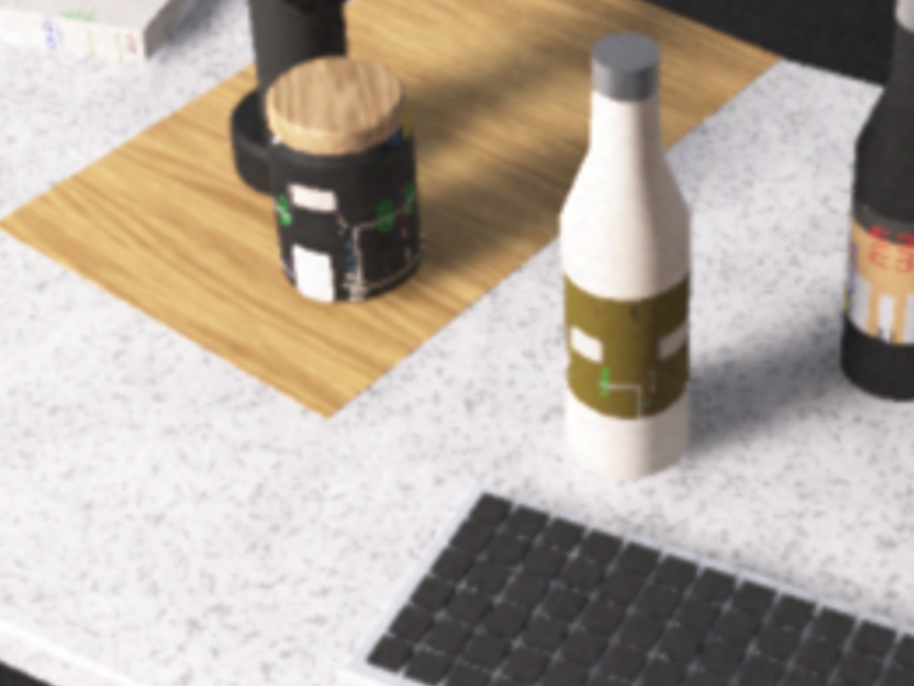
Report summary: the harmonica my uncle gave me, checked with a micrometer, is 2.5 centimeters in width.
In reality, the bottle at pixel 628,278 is 5.6 centimeters wide.
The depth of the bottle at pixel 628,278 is 98.4 centimeters.
